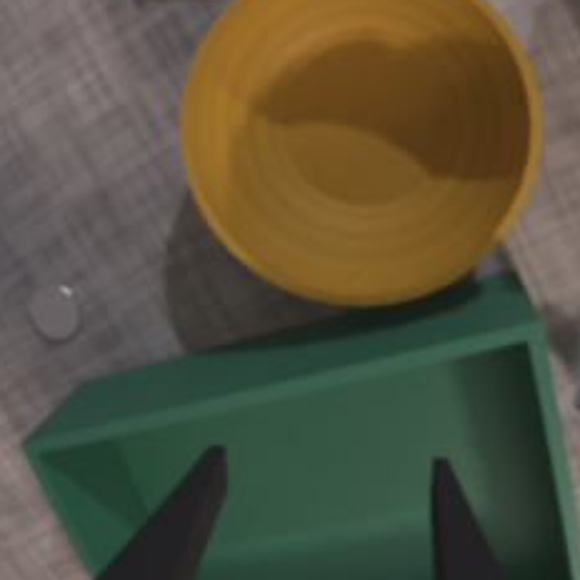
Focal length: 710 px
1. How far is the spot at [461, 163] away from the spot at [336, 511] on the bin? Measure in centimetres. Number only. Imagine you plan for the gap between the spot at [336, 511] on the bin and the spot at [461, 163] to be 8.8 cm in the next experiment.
14.1
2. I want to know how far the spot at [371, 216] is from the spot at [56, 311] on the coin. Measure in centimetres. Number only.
12.6
